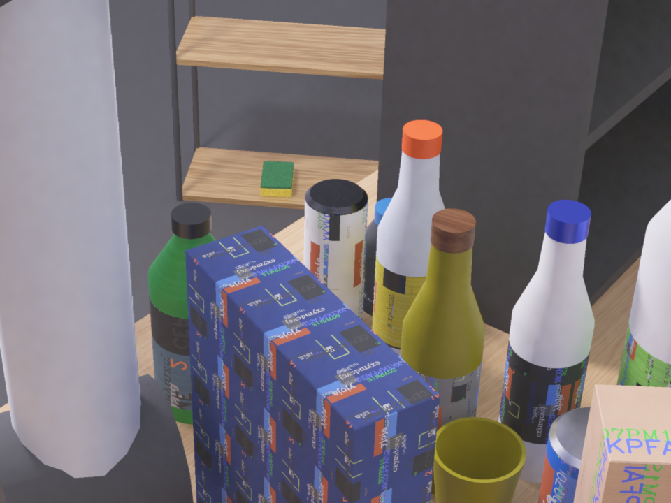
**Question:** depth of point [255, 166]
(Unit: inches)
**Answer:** 102.2 in

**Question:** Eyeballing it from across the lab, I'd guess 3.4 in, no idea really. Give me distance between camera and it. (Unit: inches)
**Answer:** 102.2 in

